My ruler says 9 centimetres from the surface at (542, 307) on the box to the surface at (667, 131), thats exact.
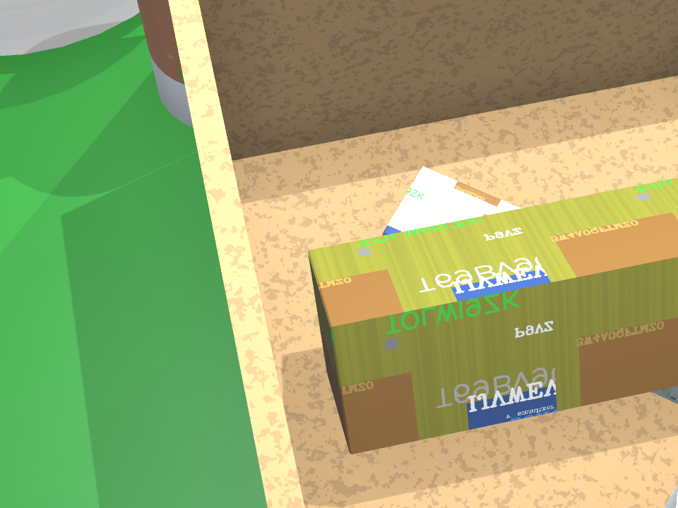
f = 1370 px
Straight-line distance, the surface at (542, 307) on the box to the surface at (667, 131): 9 centimetres.
